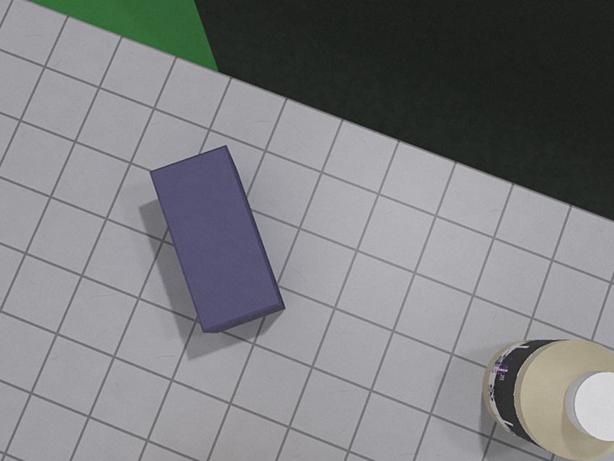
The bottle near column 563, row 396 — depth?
35.5 centimetres.
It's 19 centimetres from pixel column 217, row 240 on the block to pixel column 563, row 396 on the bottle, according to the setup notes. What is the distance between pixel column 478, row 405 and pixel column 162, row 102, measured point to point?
27.2 centimetres.
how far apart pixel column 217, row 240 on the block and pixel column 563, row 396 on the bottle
19 centimetres.
